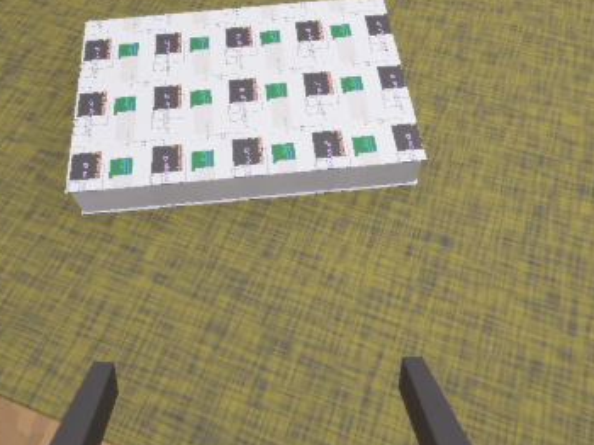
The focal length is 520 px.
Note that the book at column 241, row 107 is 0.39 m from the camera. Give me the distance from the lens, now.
Using the given value, 0.39 m.
